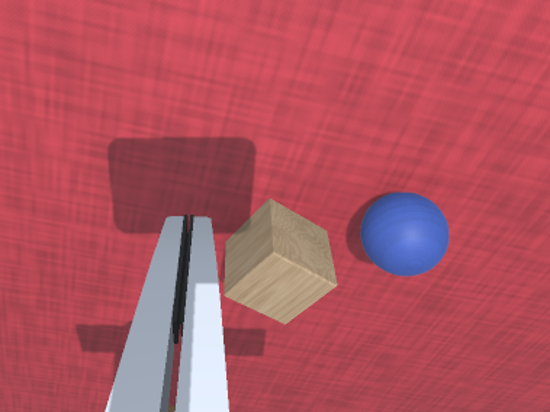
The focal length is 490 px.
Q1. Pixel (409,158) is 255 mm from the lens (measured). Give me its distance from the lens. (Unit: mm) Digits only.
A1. 255

